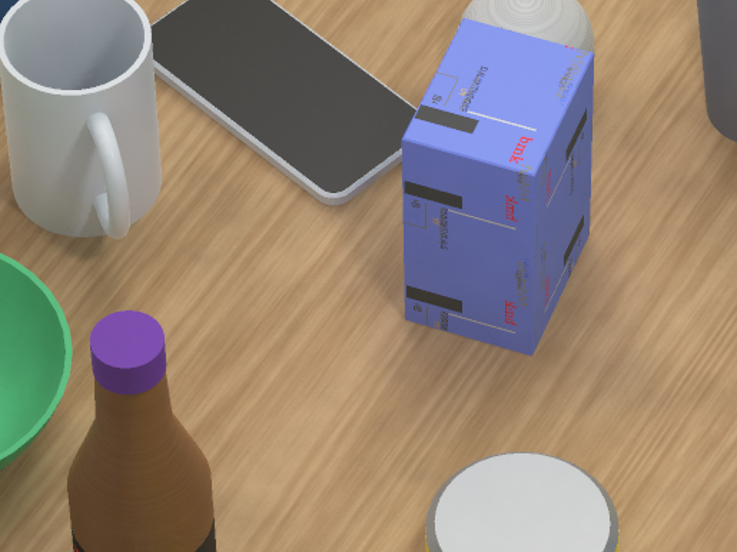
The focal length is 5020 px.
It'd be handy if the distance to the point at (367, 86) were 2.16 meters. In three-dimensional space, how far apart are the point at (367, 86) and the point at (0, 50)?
About 0.2 meters.
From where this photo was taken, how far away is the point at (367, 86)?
About 2.4 meters.
